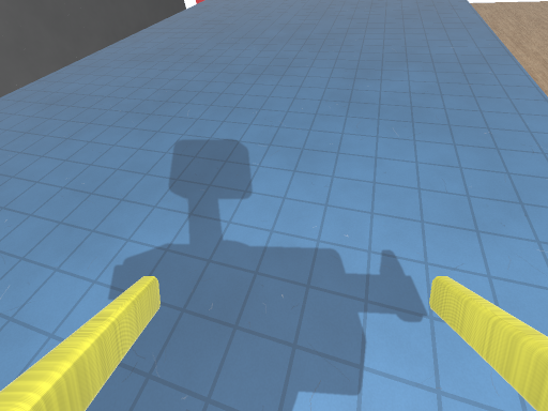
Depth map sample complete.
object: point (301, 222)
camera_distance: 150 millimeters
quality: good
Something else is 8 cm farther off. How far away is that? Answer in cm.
That would be 23 cm.
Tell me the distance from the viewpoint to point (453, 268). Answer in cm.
That's 12.4 cm.
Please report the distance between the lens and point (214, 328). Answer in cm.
11.4 cm from the camera.
